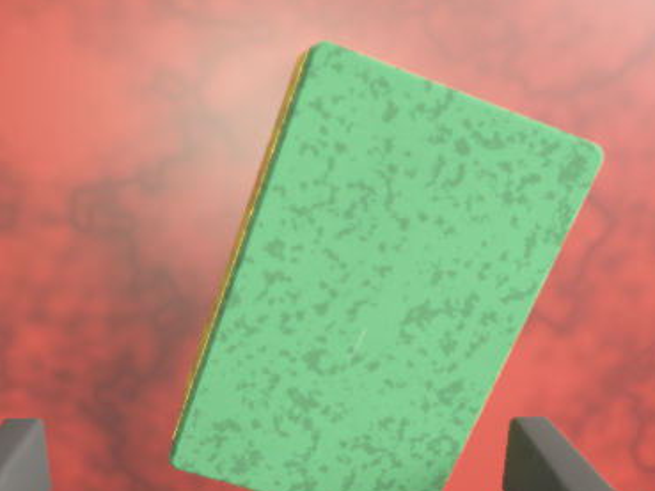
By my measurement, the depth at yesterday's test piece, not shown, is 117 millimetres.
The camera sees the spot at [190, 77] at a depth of 145 millimetres.
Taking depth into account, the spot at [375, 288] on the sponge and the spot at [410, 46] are 60 millimetres apart.
